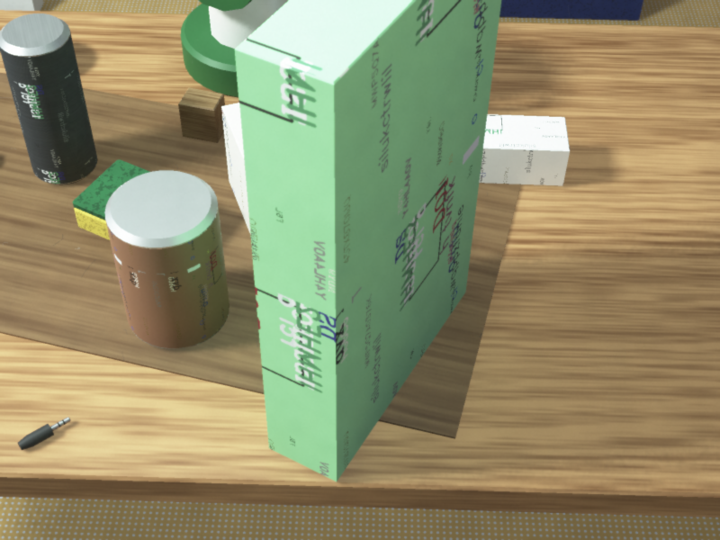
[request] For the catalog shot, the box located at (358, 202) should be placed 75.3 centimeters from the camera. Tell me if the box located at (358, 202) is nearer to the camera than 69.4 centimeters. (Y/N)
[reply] Y
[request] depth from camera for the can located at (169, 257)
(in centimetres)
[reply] 70.1 centimeters
